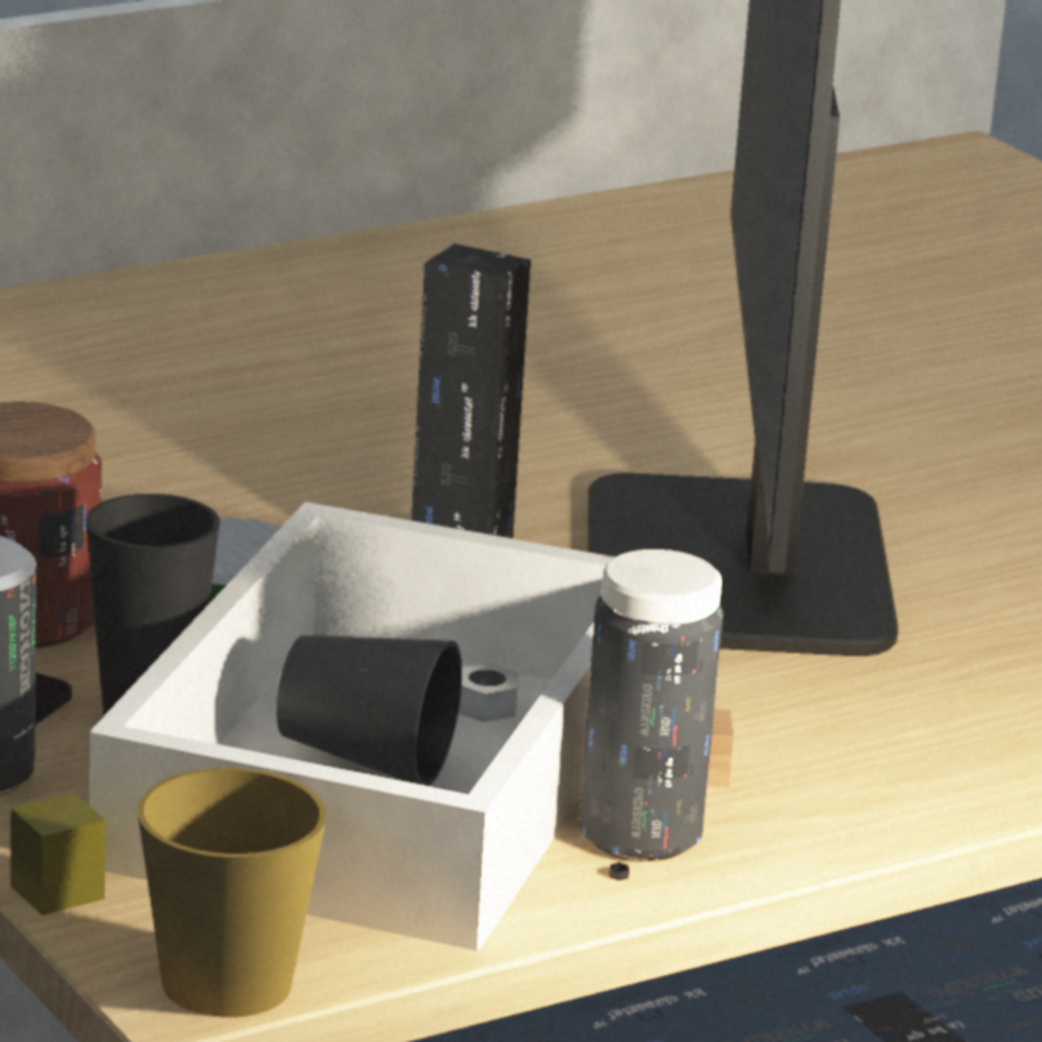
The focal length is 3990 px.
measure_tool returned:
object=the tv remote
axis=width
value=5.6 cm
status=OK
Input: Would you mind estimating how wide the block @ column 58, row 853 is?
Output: 4 cm.
